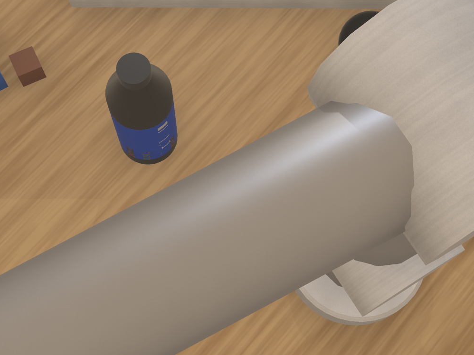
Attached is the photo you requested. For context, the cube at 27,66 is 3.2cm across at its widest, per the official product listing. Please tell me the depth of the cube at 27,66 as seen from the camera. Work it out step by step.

True size ≈ 3.2 cm (from the question)
Edges: (16, 71), (39, 61)
Apparent size = √((39 − 16)² + (71 − 61)²) = 25 px
Focal length ≈ 810 px
Distance = focal length × true size ÷ apparent size = 810 × 3.2 ÷ 25 = 103.7 cm
